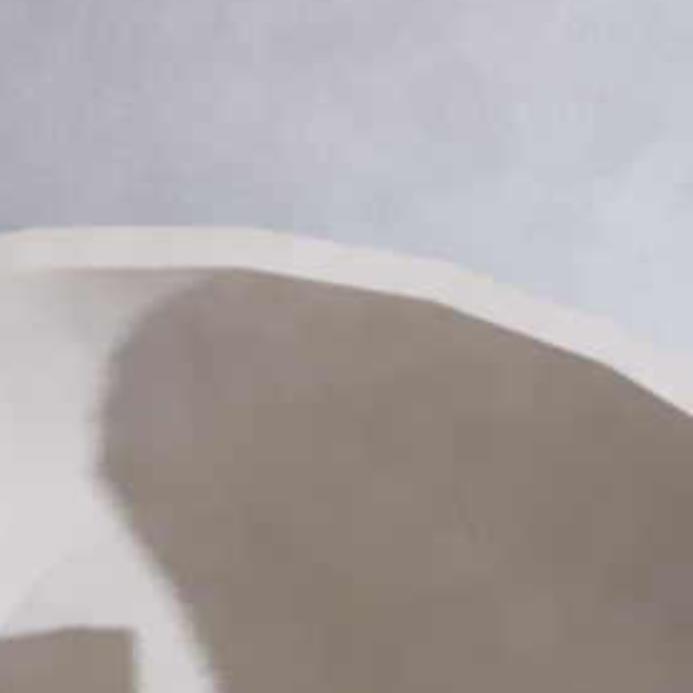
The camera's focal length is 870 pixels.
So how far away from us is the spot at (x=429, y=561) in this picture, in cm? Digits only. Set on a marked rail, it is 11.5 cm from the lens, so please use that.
11.5
